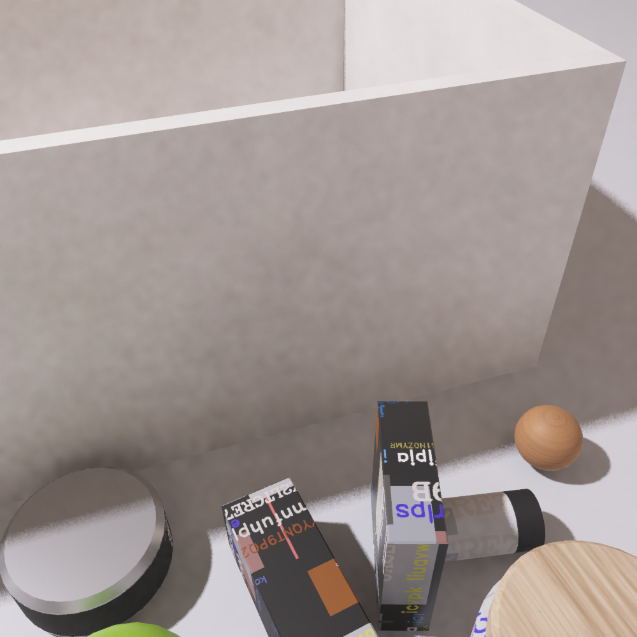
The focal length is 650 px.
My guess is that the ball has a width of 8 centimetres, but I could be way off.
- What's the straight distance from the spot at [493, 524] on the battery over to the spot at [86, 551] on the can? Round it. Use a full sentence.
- Measured in 3D, the distance from the spot at [493, 524] on the battery to the spot at [86, 551] on the can is 21 centimetres.
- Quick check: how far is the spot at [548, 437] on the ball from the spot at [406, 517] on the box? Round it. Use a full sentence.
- Taking depth into account, the spot at [548, 437] on the ball and the spot at [406, 517] on the box are 14 centimetres apart.
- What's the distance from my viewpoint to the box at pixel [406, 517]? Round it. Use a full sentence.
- Along the camera's viewing axis, the box at pixel [406, 517] is 28 centimetres out.
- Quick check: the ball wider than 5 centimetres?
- no
